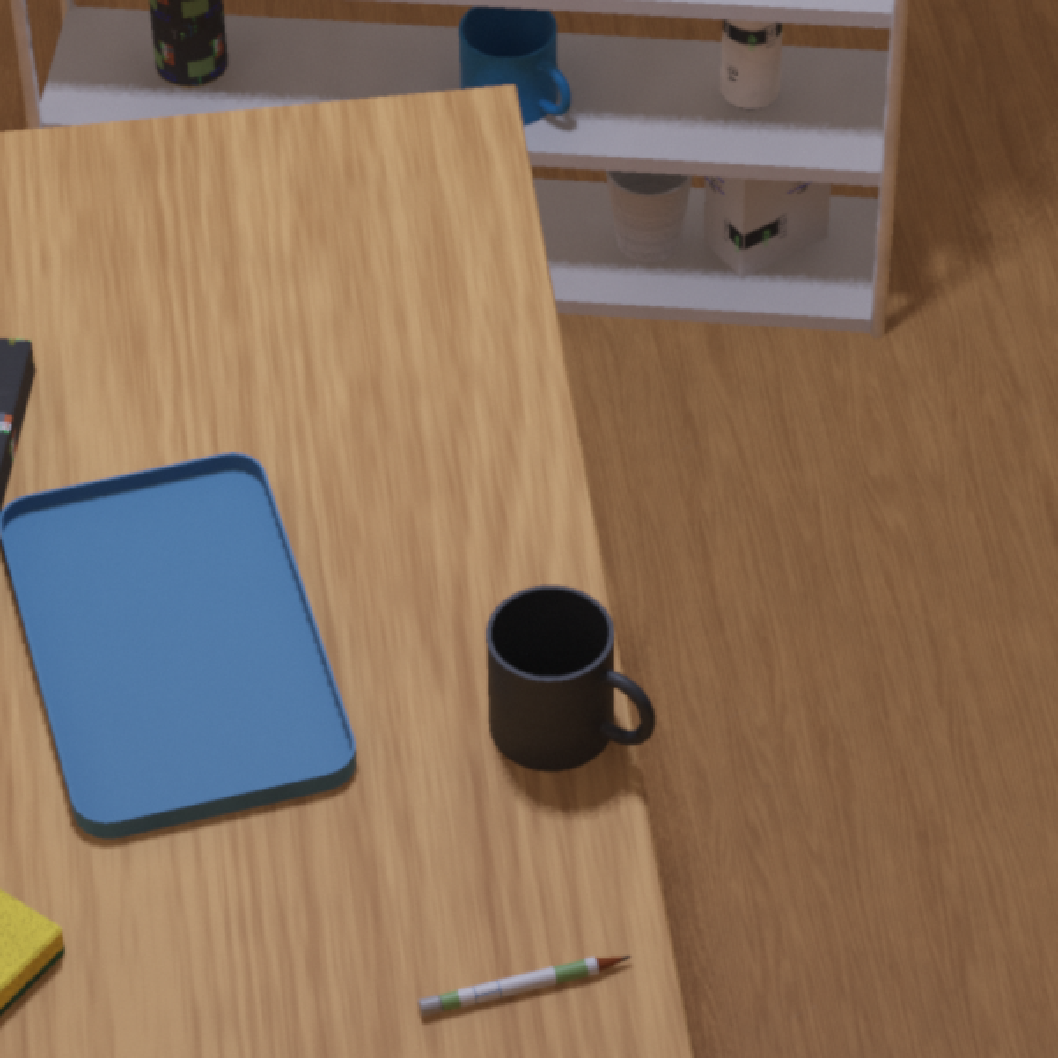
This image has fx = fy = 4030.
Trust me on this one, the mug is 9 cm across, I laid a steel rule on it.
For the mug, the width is 9 cm.
